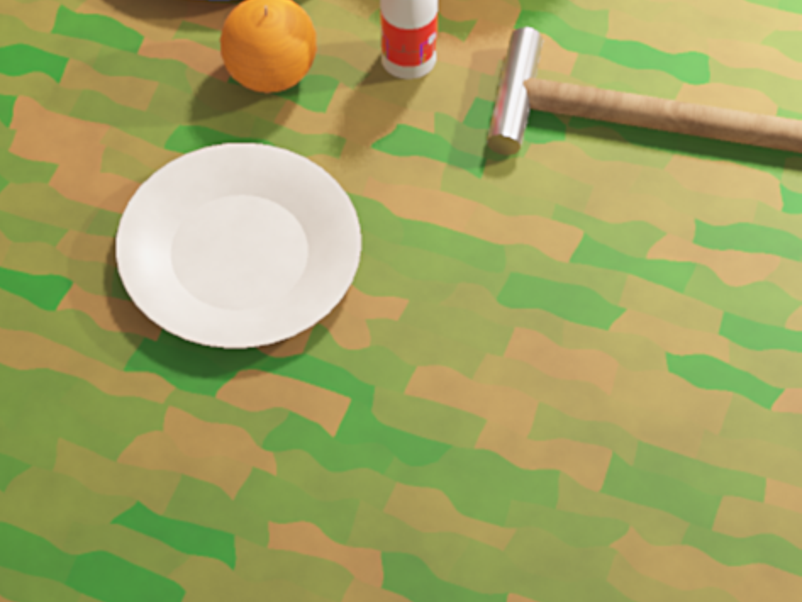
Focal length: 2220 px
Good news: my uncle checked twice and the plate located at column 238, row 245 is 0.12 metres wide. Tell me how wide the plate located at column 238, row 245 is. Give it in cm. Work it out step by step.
Physical size = 12.0 cm (your figure)
No estimate is needed, so the answer is 12.0 cm.
